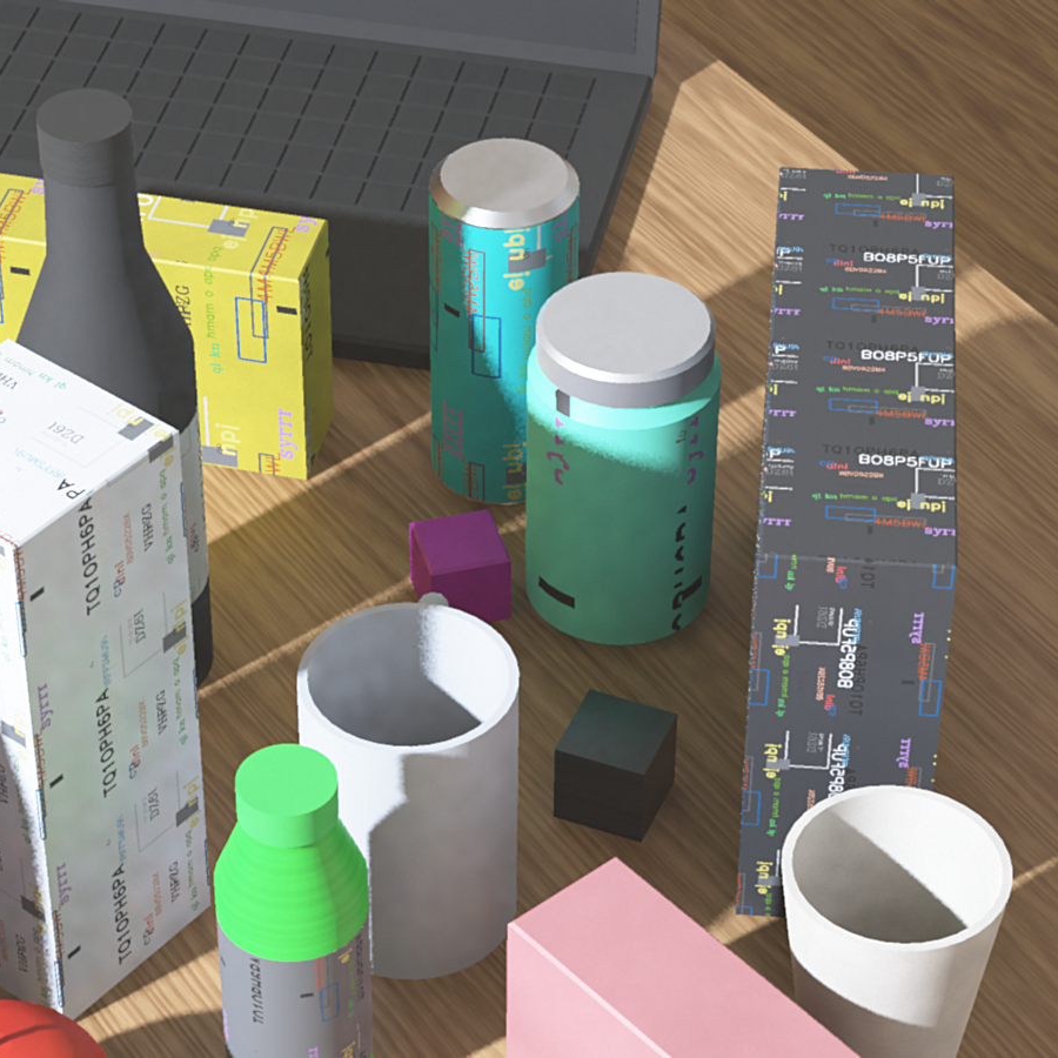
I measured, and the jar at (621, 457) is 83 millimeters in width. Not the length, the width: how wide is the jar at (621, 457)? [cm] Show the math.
Real size = 8.3 cm (as stated)
Answer: 8.3 cm
